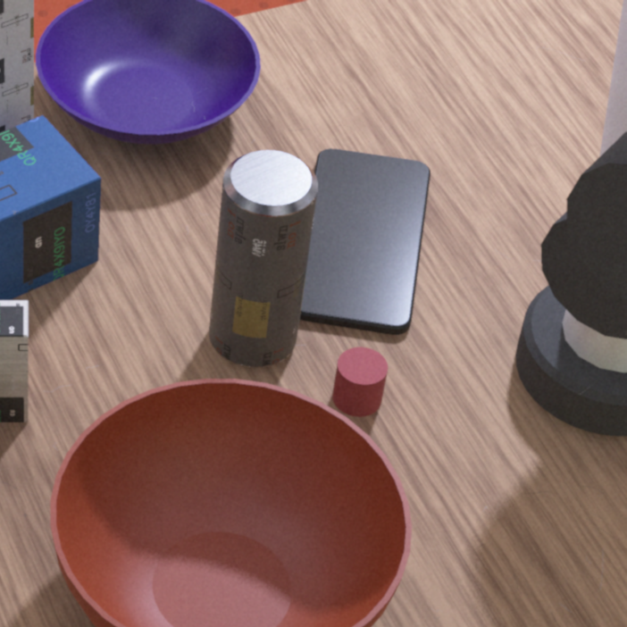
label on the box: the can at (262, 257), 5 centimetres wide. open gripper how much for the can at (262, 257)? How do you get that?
Physical size ≈ 5.0 cm (from the question)
No estimate is needed, so the answer is 5.0 cm.
